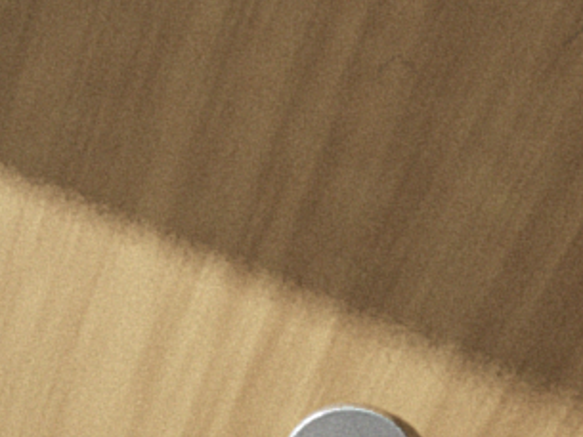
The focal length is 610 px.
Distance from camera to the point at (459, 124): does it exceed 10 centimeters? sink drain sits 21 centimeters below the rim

No

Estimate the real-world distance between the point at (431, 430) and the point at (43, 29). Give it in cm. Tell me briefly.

My estimate is 8 centimeters.

